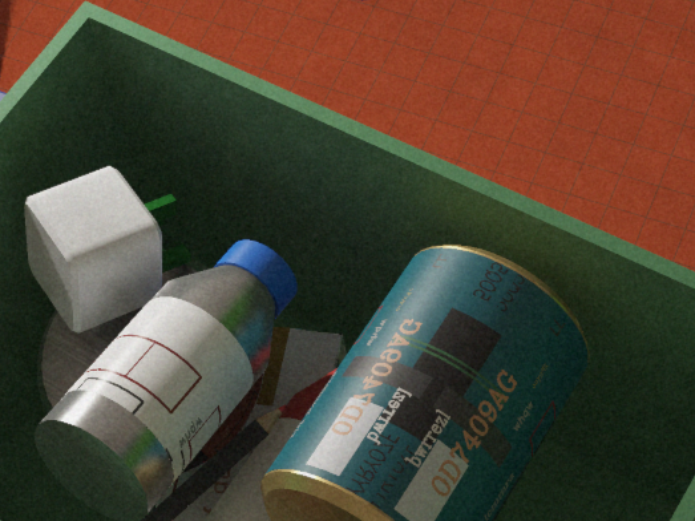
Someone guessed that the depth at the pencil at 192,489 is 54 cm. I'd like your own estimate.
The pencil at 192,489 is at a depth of 68 cm.
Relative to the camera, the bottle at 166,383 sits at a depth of 64 cm.
